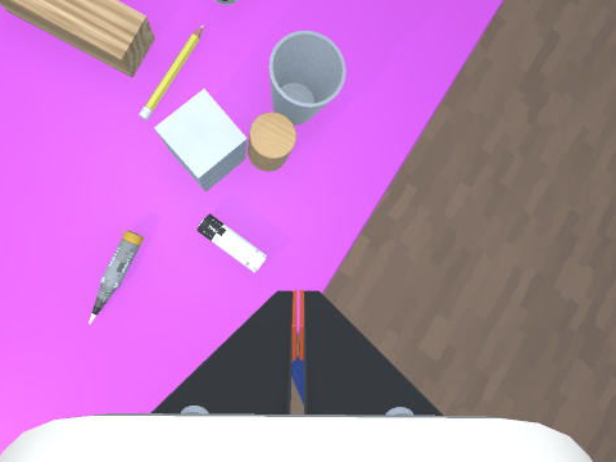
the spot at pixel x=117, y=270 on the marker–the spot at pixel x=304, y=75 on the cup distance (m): 0.259
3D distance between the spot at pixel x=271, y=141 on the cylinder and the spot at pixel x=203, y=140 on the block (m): 0.06
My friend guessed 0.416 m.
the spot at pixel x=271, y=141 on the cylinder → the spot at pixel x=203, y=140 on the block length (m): 0.06
